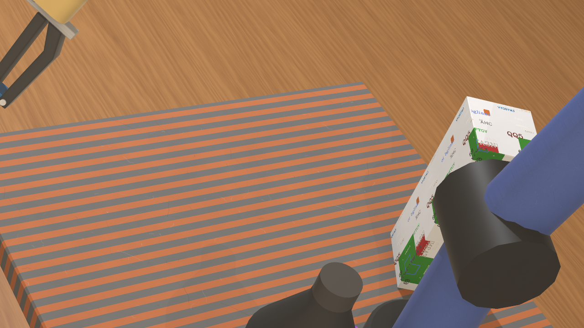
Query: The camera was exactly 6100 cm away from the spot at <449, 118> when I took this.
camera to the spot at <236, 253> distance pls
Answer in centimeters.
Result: The spot at <236, 253> sits about 120.1 cm away.
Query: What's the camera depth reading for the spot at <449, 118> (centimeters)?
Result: Roughly 275 cm. The 6100 cm figure must have the wrong number or unit.
